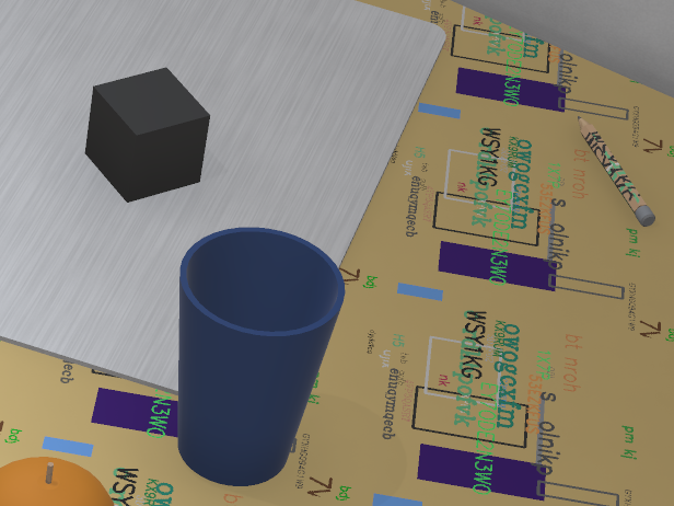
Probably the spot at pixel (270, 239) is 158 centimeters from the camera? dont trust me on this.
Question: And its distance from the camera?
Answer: 134 centimeters

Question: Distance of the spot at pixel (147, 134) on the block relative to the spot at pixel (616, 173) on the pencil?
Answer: 26 centimeters

